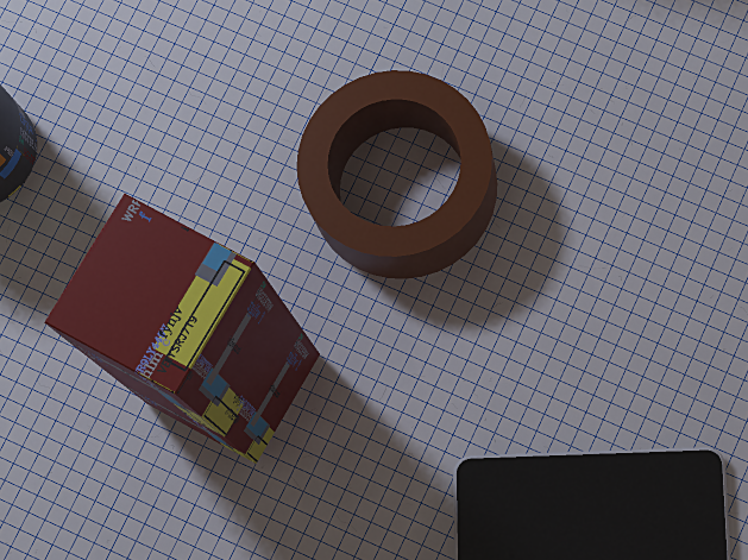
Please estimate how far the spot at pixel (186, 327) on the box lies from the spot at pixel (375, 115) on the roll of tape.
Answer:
0.248 meters
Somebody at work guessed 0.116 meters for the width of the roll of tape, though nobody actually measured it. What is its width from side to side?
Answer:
0.11 meters
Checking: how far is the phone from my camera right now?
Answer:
1.037 meters
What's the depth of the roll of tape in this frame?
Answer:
1.08 meters
